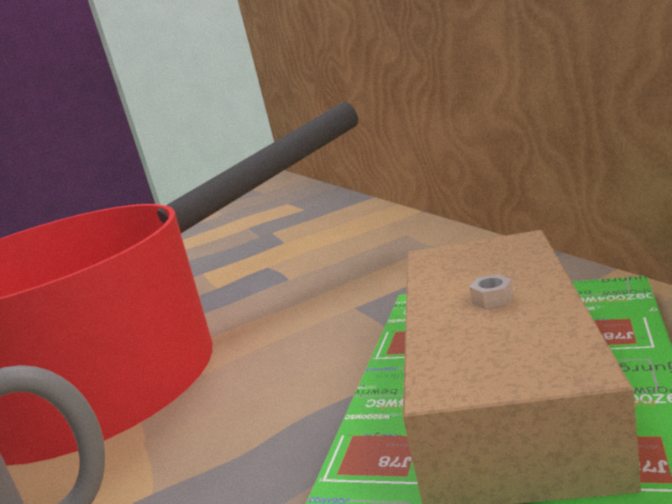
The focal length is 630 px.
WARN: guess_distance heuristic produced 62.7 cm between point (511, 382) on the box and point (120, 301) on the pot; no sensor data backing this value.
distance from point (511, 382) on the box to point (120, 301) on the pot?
Just about 21.5 cm.
